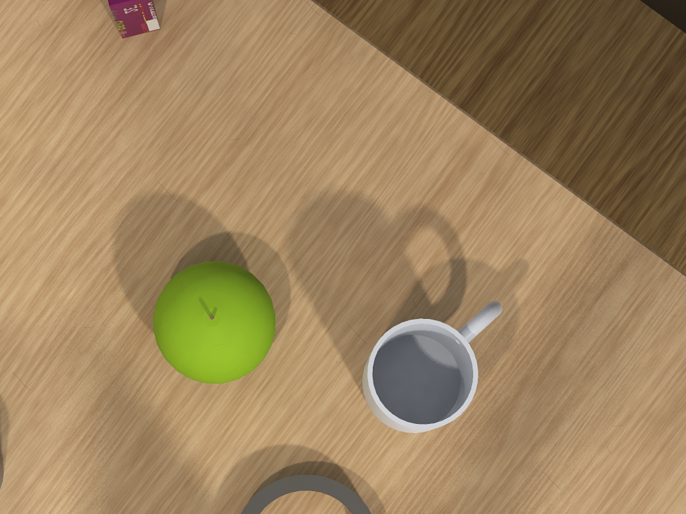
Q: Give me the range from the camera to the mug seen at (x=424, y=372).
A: 122.5 cm.
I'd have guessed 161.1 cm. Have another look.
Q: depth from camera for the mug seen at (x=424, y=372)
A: 122.5 cm.
